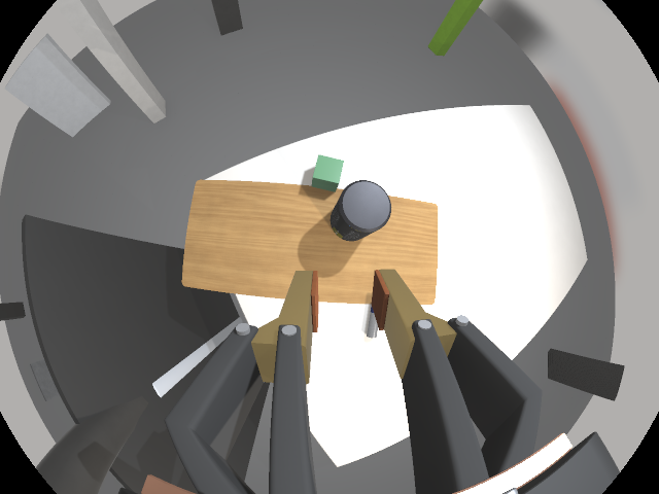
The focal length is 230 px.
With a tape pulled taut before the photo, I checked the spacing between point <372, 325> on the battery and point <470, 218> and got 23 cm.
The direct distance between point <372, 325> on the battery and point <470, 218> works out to 23 cm.
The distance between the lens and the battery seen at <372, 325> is 27 cm.
